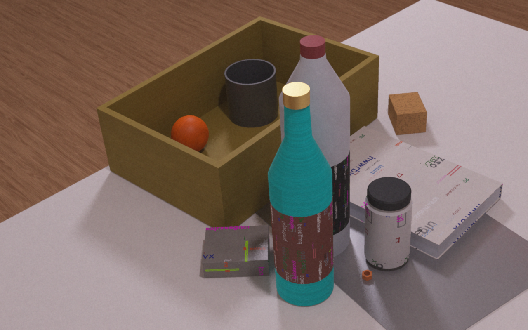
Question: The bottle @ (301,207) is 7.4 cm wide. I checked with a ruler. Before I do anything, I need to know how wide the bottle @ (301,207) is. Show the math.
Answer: Physical span ≈ 7.4 cm, as given
No estimate is needed, so the answer is 7.4 cm.
